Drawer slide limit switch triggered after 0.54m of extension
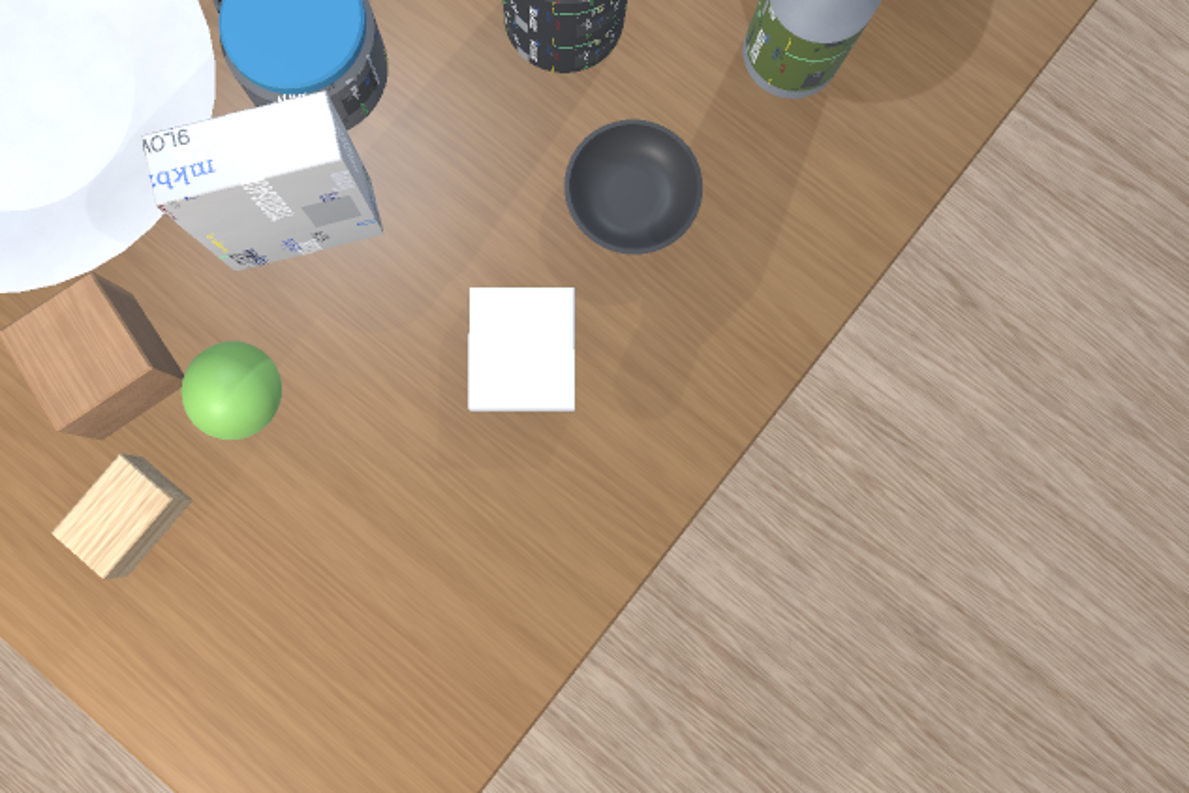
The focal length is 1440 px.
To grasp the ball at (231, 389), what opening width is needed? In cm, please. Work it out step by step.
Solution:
Distance ~ 81.3 cm
Opposite edges: (183, 390), (280, 390)
Size in pixels = 280 - 183 = 97 px
Physical size = distance * size in pixels / focal length = 81.3 * 97 / 1440 = 5.5 cm
